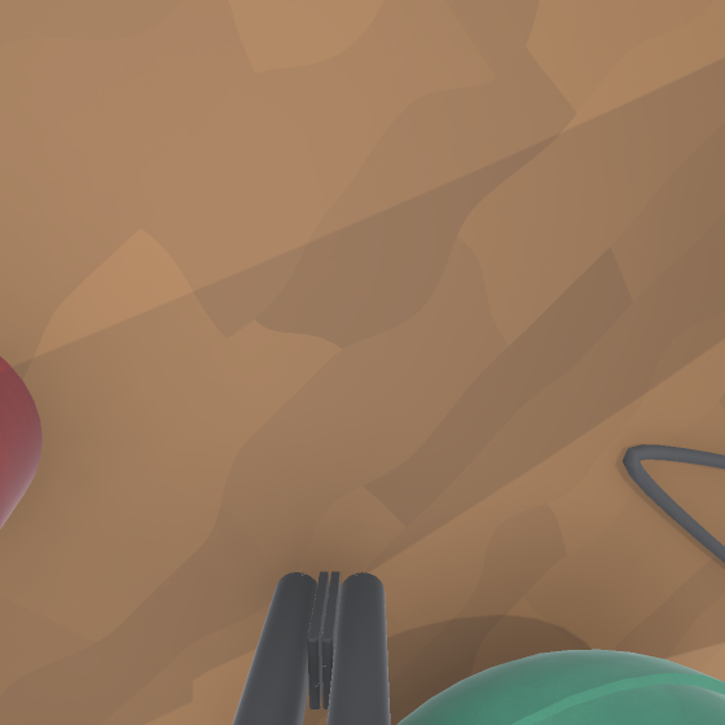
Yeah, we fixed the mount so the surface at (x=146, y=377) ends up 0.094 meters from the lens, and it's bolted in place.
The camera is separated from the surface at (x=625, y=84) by 0.11 meters.
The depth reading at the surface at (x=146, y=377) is 0.094 meters.
